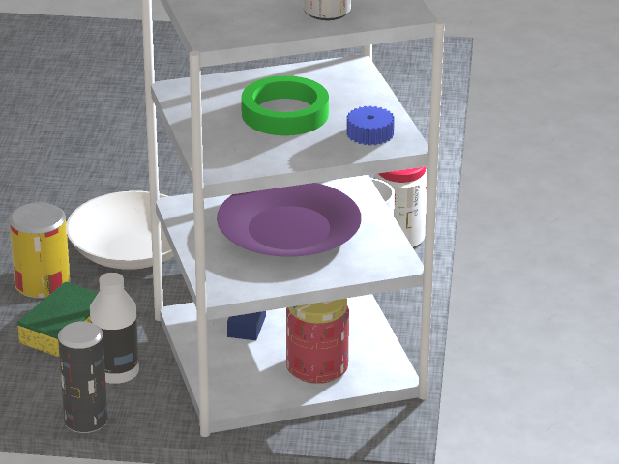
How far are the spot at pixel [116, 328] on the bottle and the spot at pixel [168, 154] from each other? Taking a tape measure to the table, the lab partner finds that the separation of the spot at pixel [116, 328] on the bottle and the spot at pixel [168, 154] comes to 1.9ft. 1.9ft
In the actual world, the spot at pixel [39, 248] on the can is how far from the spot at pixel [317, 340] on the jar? 1.4ft
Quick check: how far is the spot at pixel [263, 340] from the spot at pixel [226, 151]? 1.1ft
